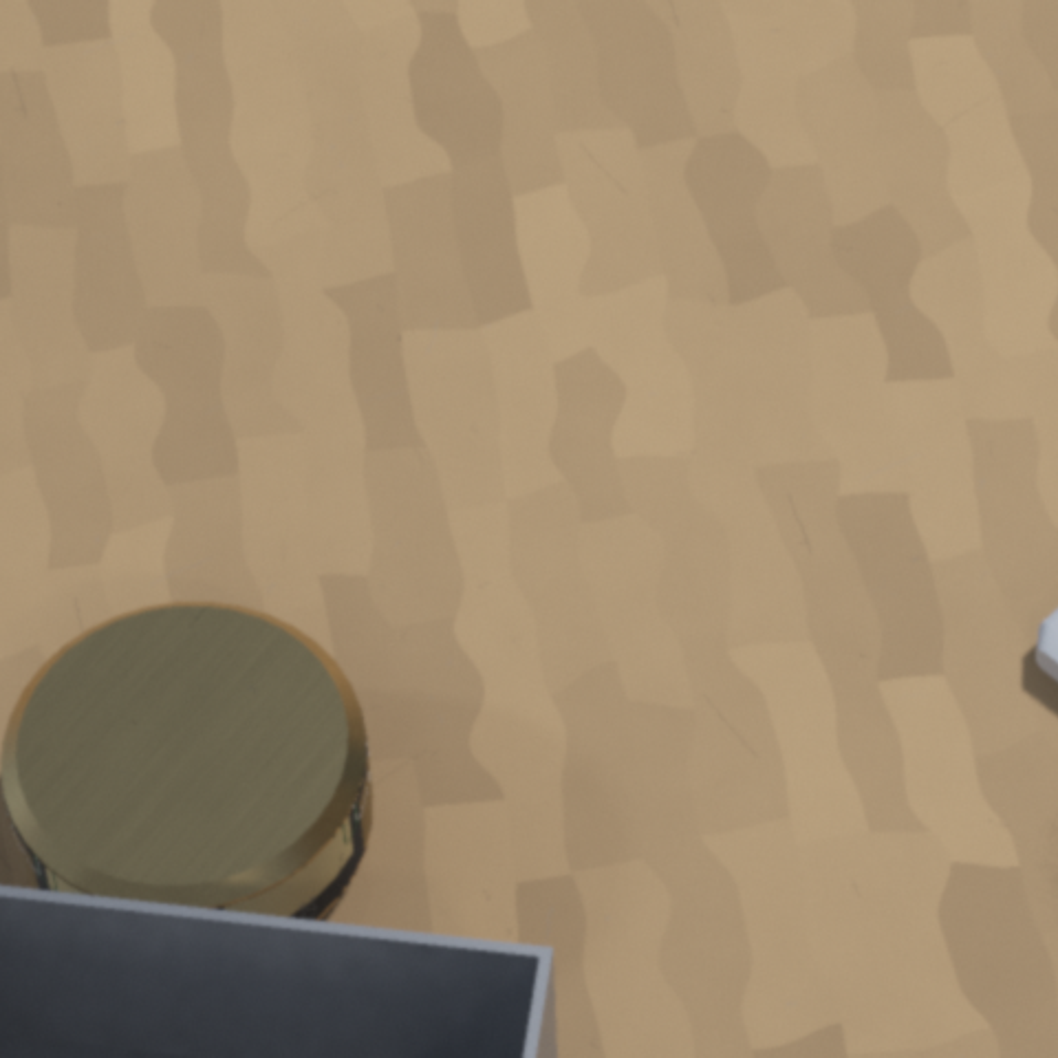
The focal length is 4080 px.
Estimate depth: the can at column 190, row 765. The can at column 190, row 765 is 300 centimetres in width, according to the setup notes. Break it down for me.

300 centimetres can't be right, so I'll go by the picture.
Real size ≈ 8.5 cm
Endpoints: (6, 732), (369, 773)
Size in the image = √((369 - 6)² + (773 - 732)²) = 365 px
Distance from the camera = focal length × real size / size in the image = 4080 × 8.5 / 365 = 95.0 cm
